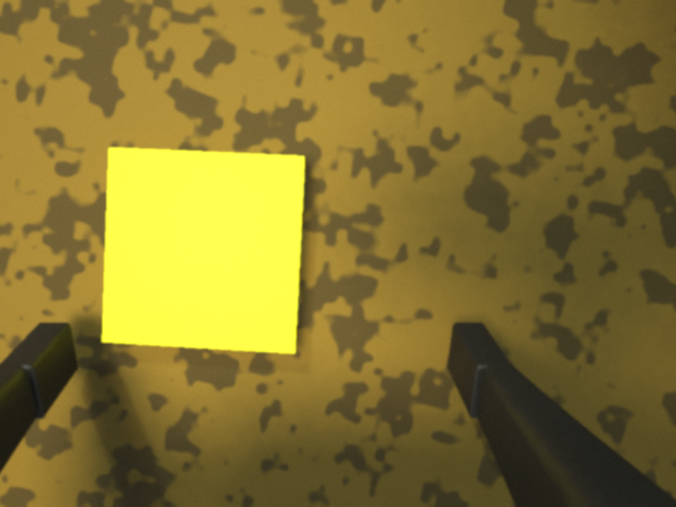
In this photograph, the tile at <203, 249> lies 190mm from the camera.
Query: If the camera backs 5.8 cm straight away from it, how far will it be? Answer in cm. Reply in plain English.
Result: Going by the figure you gave, it's 24.8 cm.
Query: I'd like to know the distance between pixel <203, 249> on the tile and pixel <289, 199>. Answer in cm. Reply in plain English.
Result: It comes to 3.7 cm.
